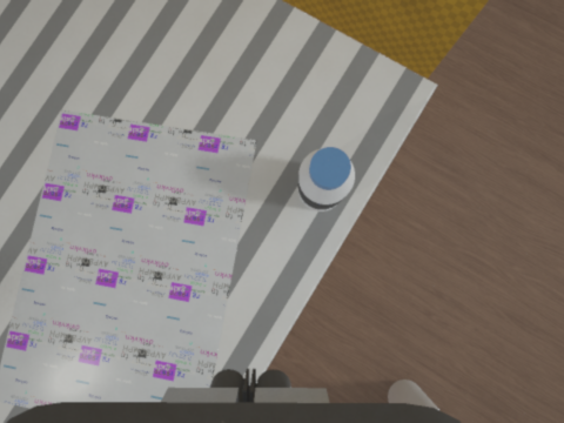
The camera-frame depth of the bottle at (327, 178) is 25.7 centimeters.
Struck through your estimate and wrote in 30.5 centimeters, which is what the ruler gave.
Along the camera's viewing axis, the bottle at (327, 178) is 30.5 centimeters out.
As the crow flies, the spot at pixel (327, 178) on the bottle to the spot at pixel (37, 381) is 40.6 centimeters.
